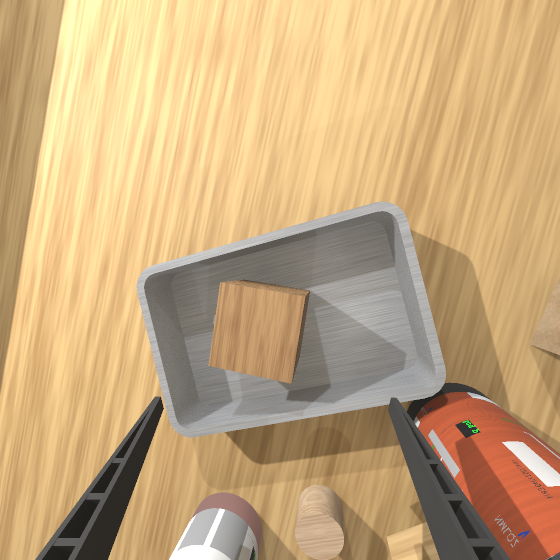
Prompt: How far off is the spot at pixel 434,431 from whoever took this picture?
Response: 15.9 centimeters

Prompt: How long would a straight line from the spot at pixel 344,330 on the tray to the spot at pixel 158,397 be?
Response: 12.7 centimeters

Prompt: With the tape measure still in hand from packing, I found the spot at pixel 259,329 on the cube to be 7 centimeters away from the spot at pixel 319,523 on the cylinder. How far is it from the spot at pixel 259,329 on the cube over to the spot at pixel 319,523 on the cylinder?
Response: 7 centimeters

